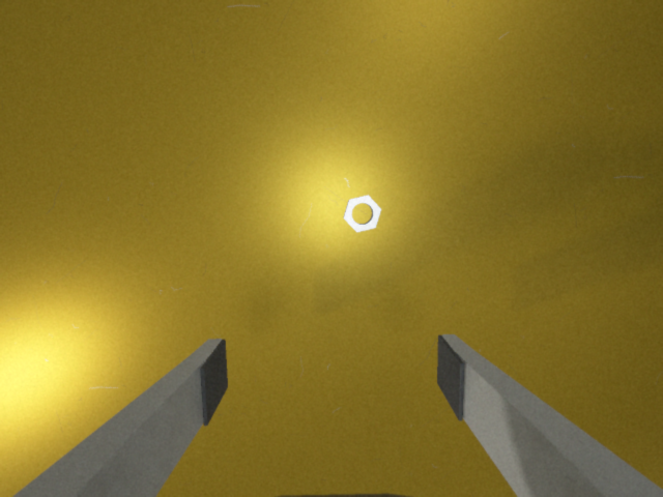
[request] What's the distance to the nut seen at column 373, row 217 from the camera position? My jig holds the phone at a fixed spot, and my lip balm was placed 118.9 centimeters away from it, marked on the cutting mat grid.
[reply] roughly 18.8 centimeters
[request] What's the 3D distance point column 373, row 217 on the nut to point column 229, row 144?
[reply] roughly 8 centimeters
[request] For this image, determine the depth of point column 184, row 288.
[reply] roughly 20 centimeters
